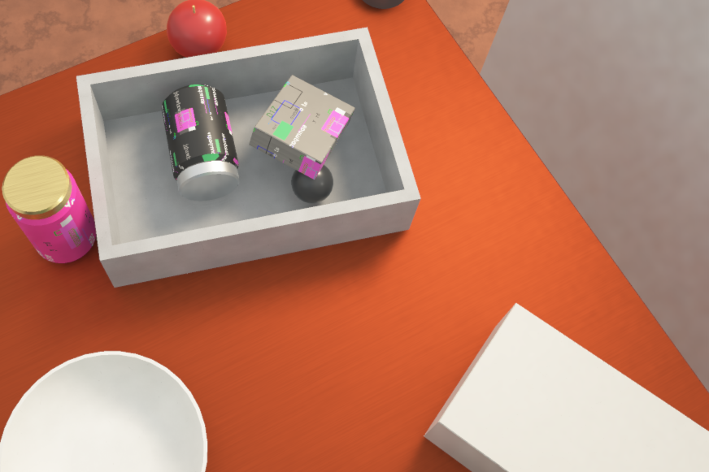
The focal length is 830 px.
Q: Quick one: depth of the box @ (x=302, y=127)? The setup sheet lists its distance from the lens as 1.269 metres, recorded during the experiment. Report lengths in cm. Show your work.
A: Depth = 126.9 cm (from the question)
There's nothing to calculate: the depth is 126.9 cm.
